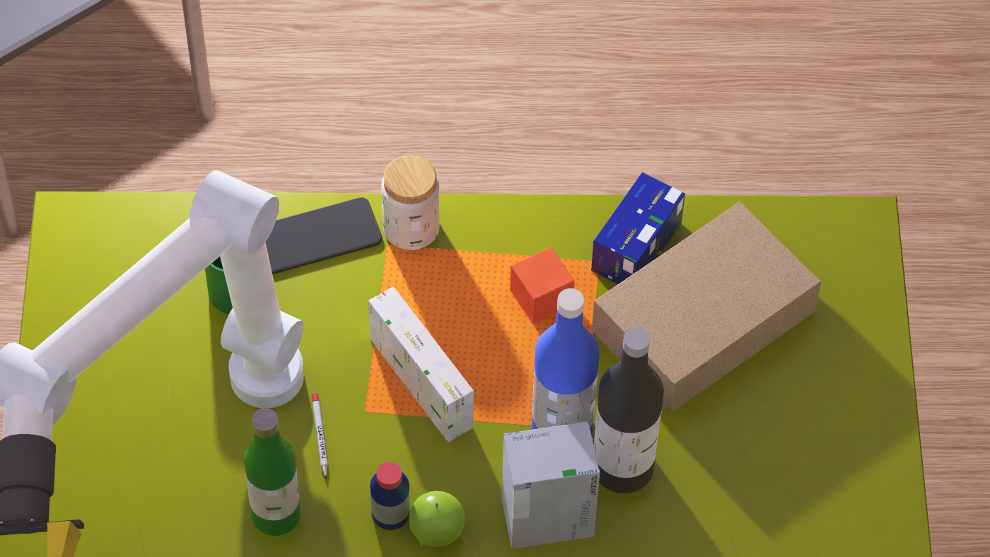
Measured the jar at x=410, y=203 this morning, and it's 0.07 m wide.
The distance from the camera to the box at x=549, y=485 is 3.12 m.
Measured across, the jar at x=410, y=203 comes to 0.07 m.
